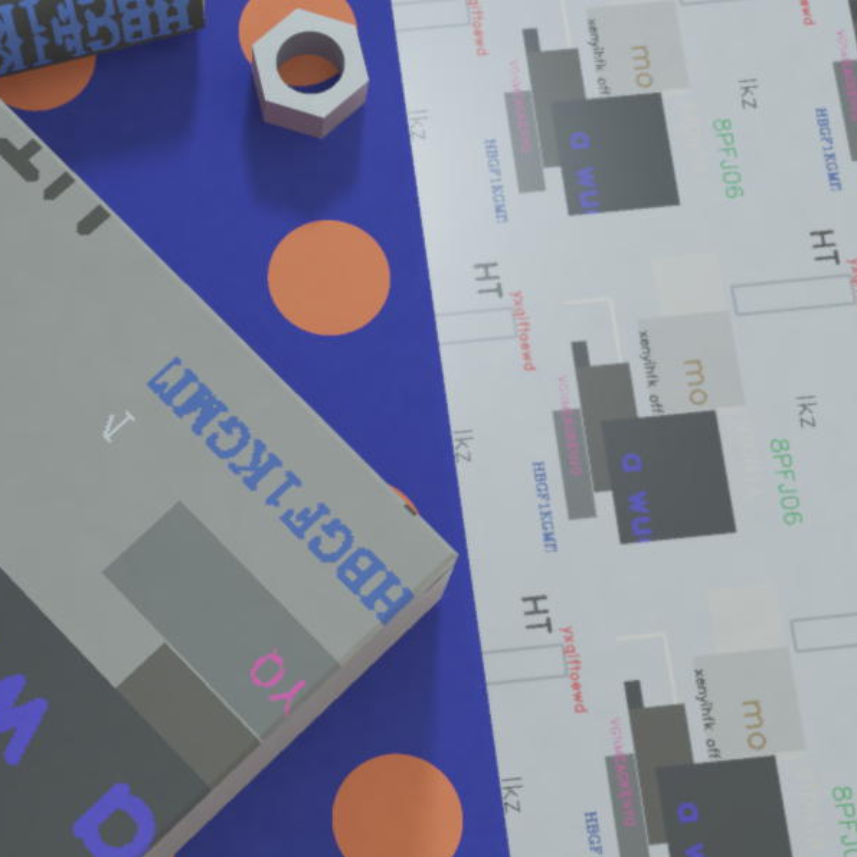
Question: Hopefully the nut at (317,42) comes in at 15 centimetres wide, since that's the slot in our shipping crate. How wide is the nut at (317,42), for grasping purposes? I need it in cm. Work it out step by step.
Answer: Distance ≈ 38.6 cm
Edge pixels: (255, 86), (363, 60)
Apparent size = √((363 − 255)² + (86 − 60)²) = 111 px
Focal length ≈ 2550 px
Physical size = distance × apparent size / focal length = 38.6 × 111 / 2550 = 1.7 cm
